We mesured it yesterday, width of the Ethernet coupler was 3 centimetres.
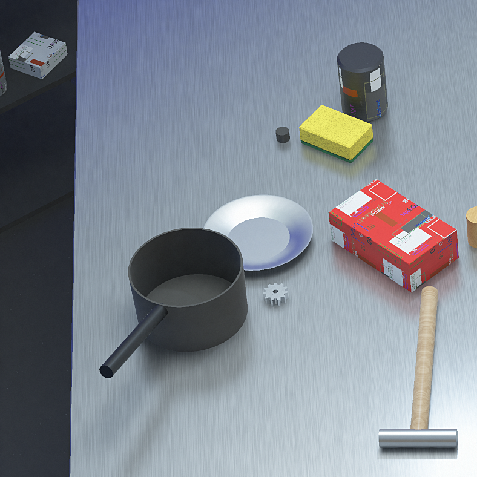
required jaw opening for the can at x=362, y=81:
7 centimetres
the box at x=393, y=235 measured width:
12 centimetres
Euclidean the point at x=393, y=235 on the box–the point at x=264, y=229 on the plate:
23 centimetres
